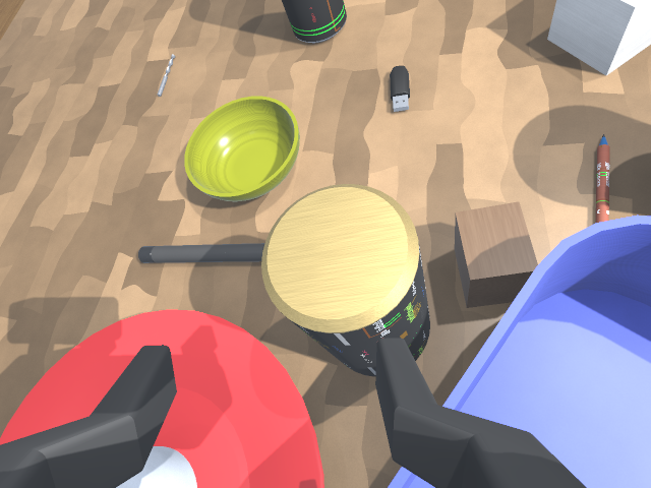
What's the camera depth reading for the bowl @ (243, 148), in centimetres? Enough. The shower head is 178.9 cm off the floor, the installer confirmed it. Looks like 36.9 cm.
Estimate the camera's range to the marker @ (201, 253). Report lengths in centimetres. 32.3 cm or so.
